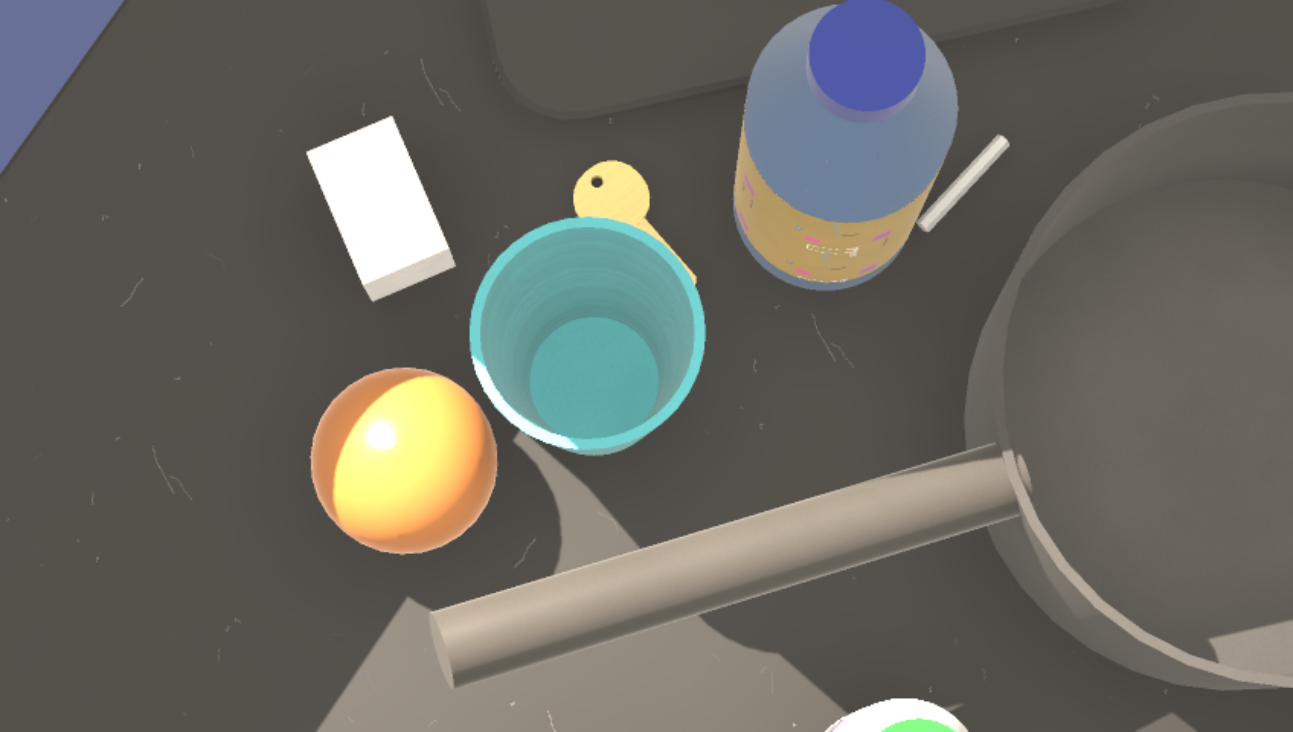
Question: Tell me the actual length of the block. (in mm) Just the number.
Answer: 50

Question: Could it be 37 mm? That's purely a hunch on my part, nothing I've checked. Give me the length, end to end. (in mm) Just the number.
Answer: 50

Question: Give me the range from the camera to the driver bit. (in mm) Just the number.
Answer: 894

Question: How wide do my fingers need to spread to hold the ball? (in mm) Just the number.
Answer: 55

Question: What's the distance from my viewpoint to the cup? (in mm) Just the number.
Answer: 888

